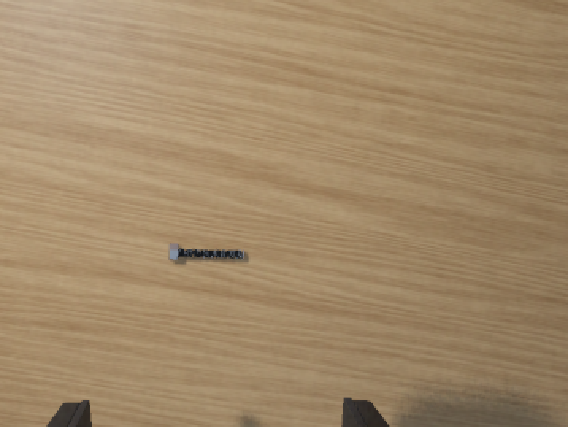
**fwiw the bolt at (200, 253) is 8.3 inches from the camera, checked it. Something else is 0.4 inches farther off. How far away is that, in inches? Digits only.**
8.7

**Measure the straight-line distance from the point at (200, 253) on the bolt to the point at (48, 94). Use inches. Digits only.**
4.8

